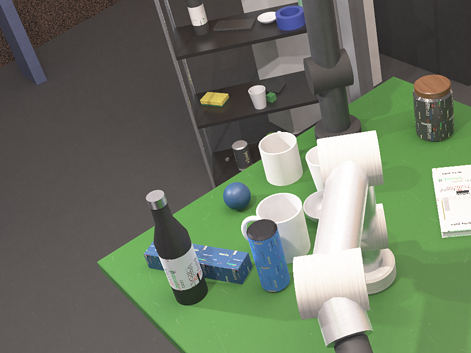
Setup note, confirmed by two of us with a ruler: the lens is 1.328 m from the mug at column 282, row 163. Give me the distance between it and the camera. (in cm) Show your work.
Depth = 132.8 cm (as stated)
There's nothing to calculate: the depth is 132.8 cm.
